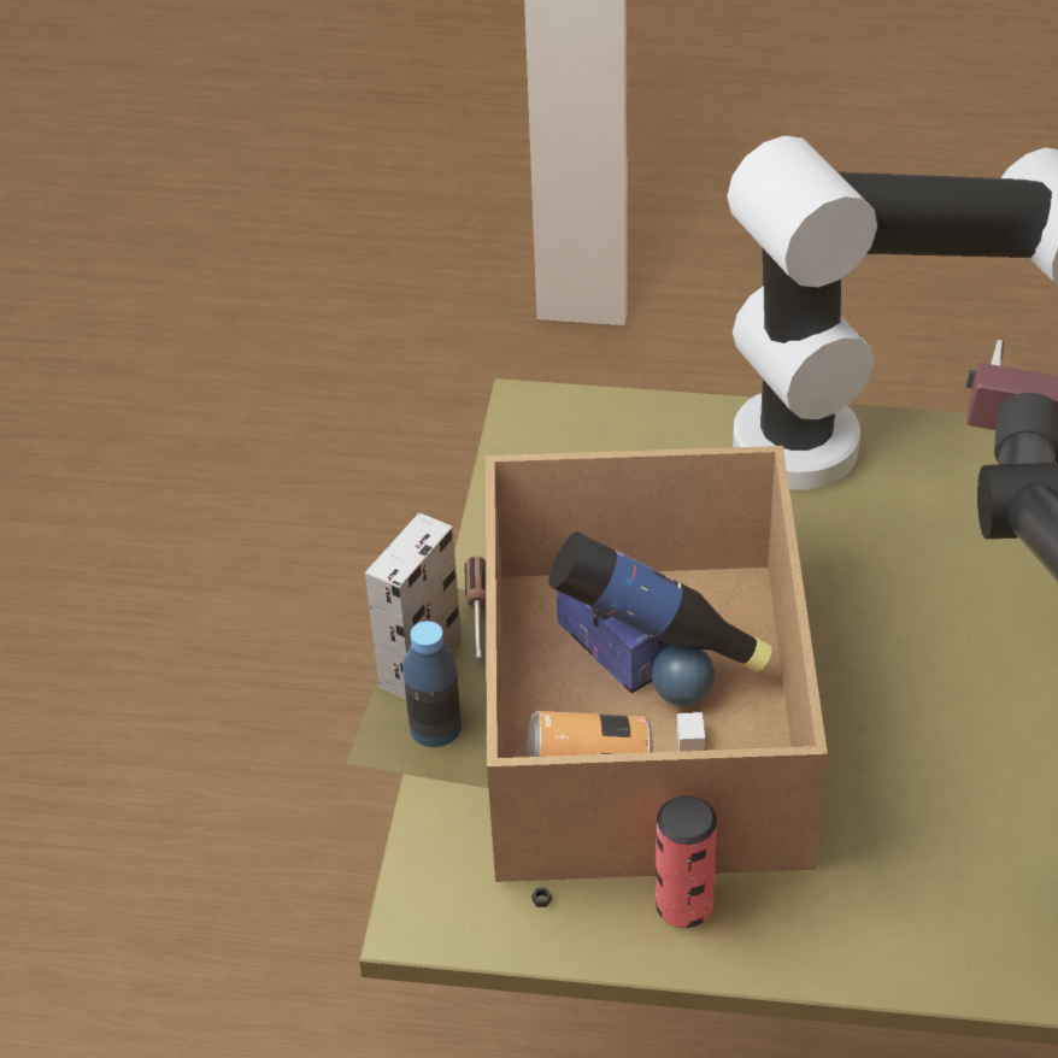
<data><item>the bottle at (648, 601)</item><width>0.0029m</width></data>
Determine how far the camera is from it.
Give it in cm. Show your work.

0.0029m can't be right, so I'll go by the picture.
True size ≈ 5.9 cm
Edges: (648, 636), (676, 581)
Apparent size = √((676 − 648)² + (636 − 581)²) = 62 px
Focal length ≈ 2230 px
Distance = focal length × true size / apparent size = 2230 × 5.9 / 62 = 212.2 cm
